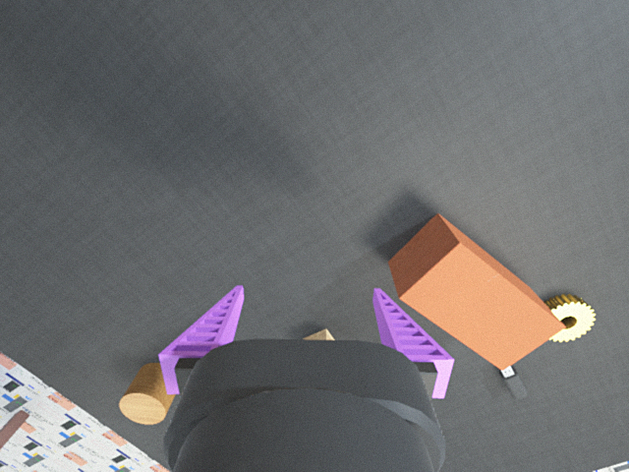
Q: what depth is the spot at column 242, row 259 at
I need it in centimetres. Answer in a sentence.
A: I'd estimate 26.4 cm.
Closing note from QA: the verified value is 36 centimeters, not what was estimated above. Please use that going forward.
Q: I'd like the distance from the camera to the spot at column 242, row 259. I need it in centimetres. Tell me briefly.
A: Based on your figure, 36 cm.
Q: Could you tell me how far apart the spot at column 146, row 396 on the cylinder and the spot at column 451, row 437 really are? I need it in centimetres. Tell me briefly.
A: Straight line: 40.4 cm.
